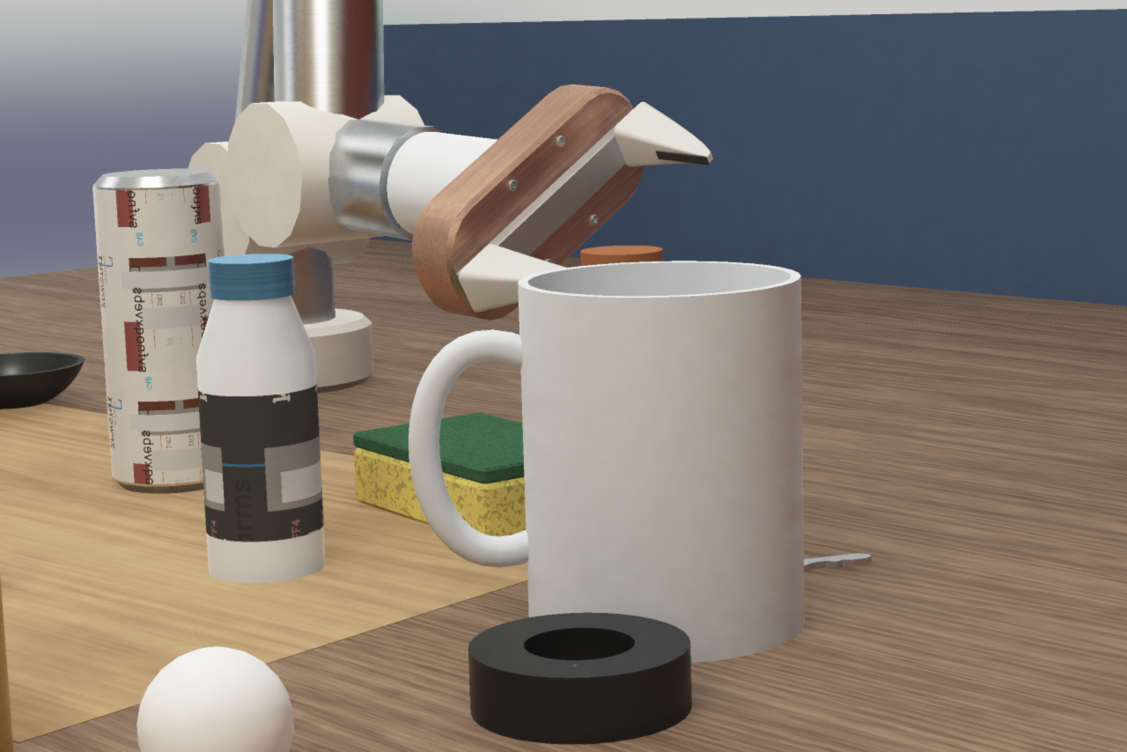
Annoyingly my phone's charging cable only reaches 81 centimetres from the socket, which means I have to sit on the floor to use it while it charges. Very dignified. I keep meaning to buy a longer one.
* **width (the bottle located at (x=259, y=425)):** 4 centimetres
